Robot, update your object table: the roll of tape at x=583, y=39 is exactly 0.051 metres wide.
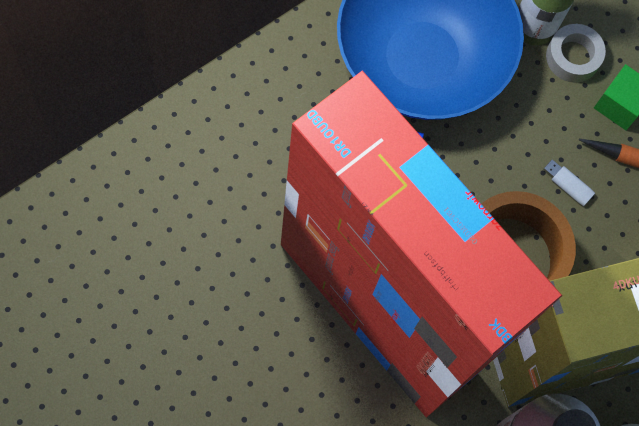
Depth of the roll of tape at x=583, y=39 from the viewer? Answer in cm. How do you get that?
Actual span = 5.1 cm (from the question)
Edge pixels: (551, 39), (599, 66)
Span in the image = √((599 - 551)² + (66 - 39)²) = 55 px
Focal length ≈ 1240 px
Depth = focal length × actual span / span in the image = 1240 × 5.1 / 55 = 115.0 cm
